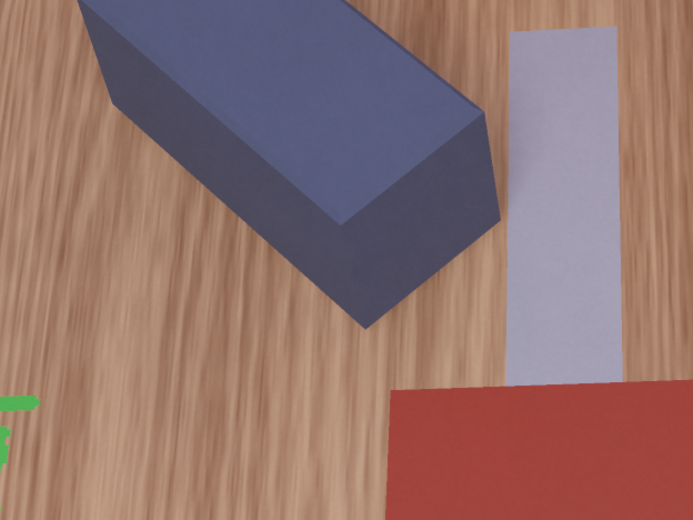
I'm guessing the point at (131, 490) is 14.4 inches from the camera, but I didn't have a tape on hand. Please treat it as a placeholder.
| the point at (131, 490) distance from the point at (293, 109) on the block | 2.6 inches. |
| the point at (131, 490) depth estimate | 16.4 inches. |
